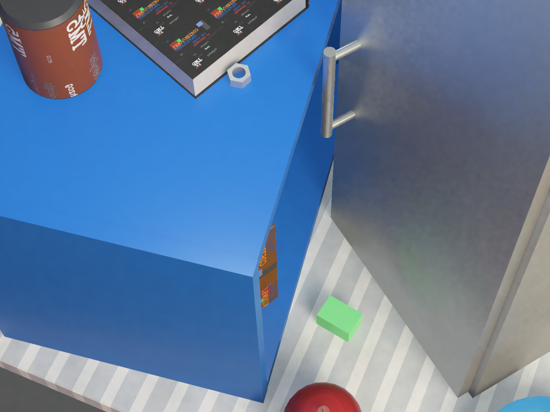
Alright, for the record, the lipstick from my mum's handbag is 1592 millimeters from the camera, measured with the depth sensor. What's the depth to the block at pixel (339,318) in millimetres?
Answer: 1239 millimeters
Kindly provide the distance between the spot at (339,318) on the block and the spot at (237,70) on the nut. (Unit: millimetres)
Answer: 342 millimeters
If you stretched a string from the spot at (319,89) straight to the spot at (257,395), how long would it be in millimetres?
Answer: 401 millimeters
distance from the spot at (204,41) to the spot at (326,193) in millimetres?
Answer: 378 millimeters
